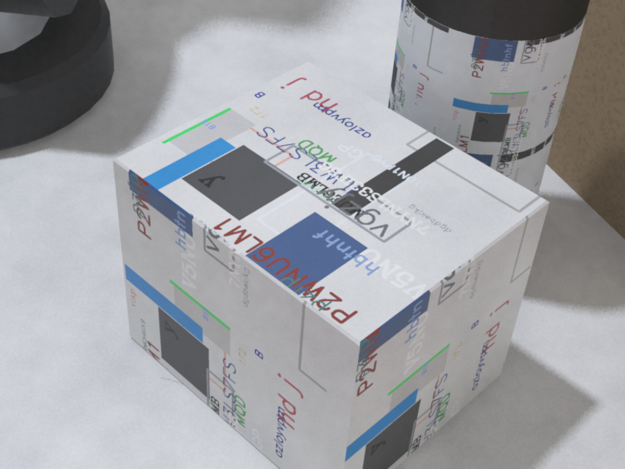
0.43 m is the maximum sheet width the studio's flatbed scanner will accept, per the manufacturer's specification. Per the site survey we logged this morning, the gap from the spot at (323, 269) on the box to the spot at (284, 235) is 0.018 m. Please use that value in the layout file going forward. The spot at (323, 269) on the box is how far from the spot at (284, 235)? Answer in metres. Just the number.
0.018
